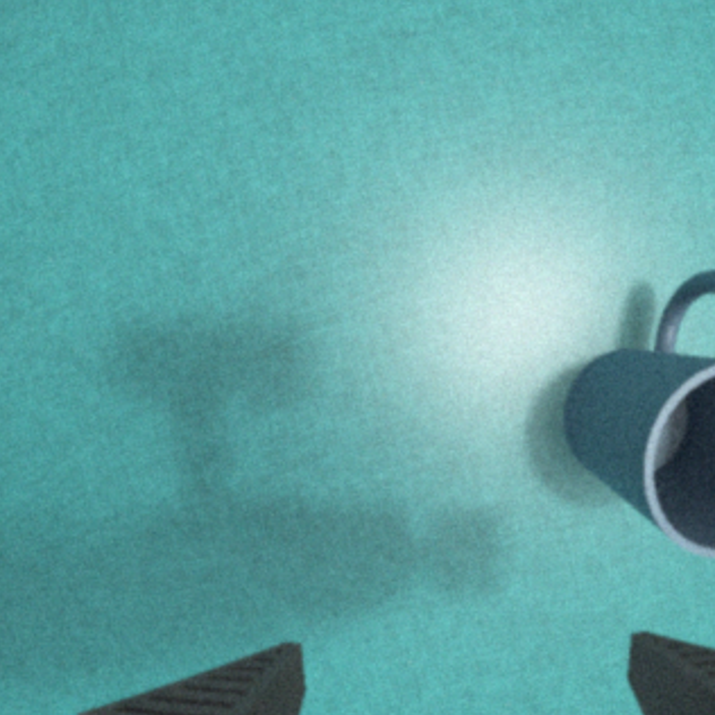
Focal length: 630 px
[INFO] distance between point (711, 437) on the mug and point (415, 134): 203 millimetres
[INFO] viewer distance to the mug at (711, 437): 255 millimetres
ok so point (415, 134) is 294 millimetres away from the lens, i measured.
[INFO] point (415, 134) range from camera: 294 millimetres
